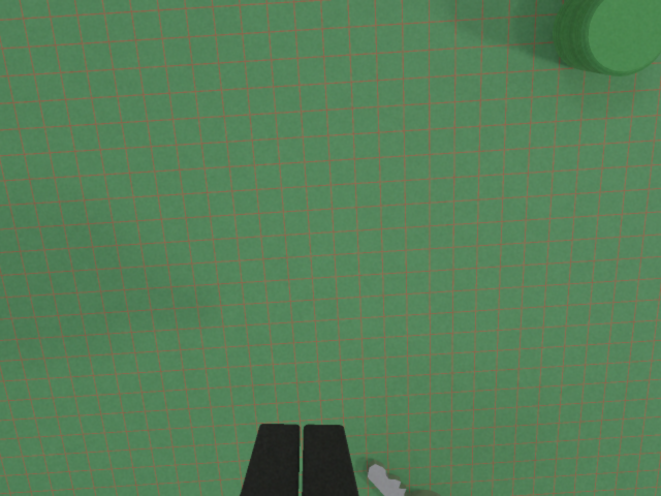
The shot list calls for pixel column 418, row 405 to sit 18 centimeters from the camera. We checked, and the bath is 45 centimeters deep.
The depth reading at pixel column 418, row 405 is 24 centimeters.
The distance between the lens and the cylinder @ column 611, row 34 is 18 centimeters.
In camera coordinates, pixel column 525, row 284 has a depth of 23 centimeters.
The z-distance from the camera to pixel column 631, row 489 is 26 centimeters.
